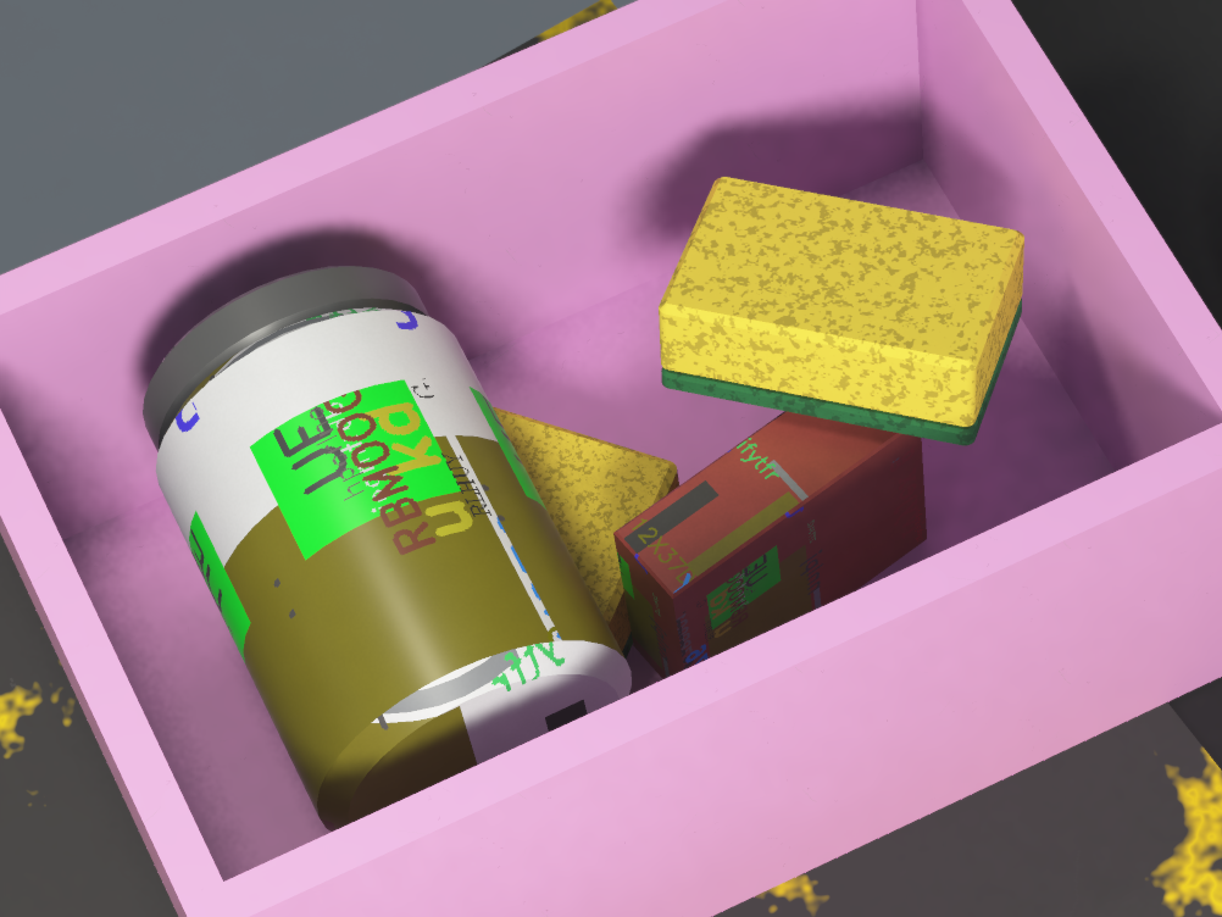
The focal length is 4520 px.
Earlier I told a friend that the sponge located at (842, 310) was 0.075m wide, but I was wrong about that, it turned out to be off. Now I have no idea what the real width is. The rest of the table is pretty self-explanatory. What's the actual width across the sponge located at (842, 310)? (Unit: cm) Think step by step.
Depth ≈ 120.6 cm
Edges: (819, 417), (861, 202)
Span in pixels = √((861 − 819)² + (417 − 202)²) = 219 px
Actual span = depth × span in pixels / focal length = 120.6 × 219 / 4520 = 5.8 cm
